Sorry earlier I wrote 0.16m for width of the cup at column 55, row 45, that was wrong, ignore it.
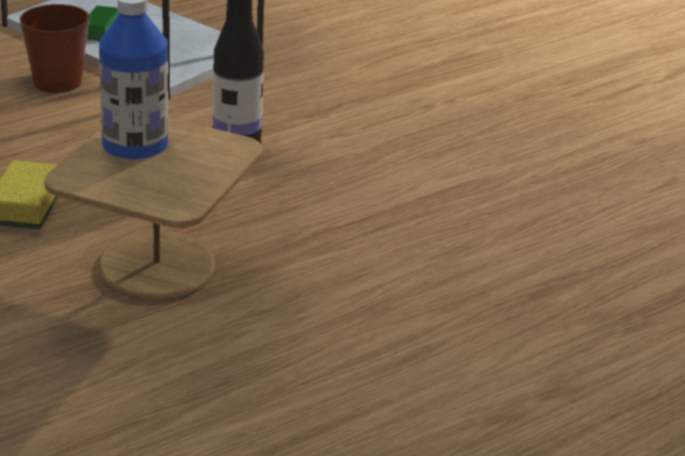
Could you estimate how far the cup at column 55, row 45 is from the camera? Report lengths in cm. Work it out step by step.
Physical size: about 7.7 cm
Opposite edges: (26, 48), (85, 48)
Size in the image = 85 - 26 = 59 px
Focal length: about 1400 px
Depth = focal length * physical size / size in the image = 1400 * 7.7 / 59 = 182.7 cm
